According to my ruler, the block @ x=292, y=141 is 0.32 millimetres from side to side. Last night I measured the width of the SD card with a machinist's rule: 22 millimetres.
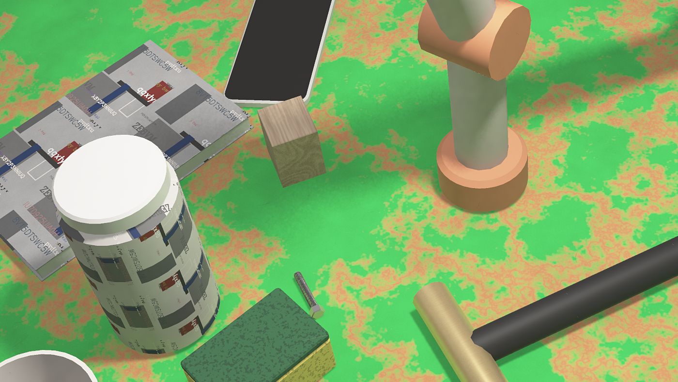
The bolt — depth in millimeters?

809 millimetres.

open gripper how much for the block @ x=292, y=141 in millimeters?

That 0.32 millimetres doesn't fit this picture. I'd estimate 40 millimetres.

